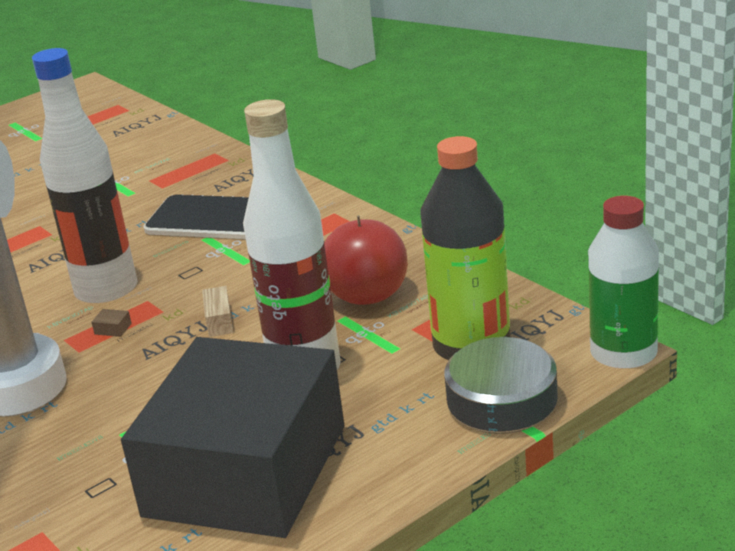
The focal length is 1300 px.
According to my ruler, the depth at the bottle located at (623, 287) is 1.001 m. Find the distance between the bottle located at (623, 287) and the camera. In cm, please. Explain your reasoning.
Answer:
Depth ≈ 100.1 cm (from the question)
Answer: 100.1 cm
